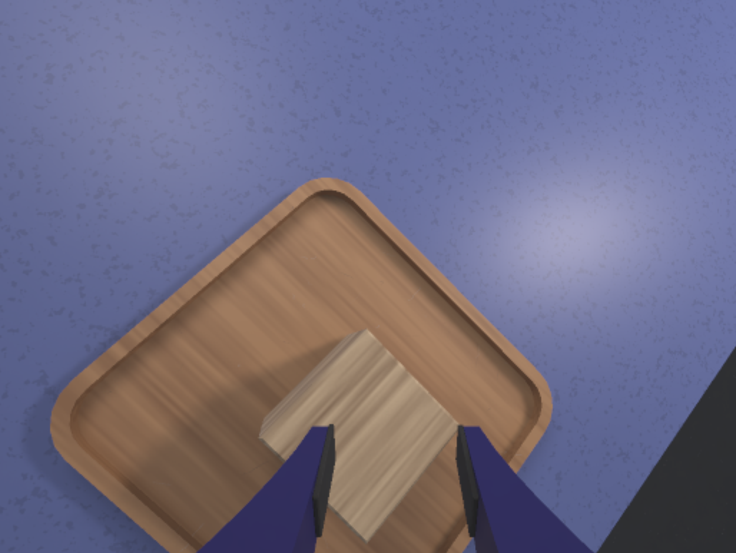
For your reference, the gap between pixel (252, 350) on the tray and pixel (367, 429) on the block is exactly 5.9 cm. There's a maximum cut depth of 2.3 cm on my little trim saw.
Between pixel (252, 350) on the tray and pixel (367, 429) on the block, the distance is 5.9 cm.
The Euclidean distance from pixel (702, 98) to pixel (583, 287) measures 14.9 cm.
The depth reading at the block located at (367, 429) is 12 cm.
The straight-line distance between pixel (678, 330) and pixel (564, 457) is 9.1 cm.
